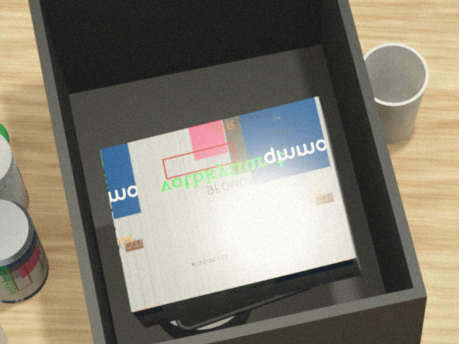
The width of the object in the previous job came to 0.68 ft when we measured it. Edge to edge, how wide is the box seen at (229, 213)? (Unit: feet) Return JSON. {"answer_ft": 0.7}
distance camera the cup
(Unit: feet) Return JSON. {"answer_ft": 6.1}
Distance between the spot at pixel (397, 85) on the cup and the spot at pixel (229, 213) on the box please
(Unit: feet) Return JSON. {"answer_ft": 1}
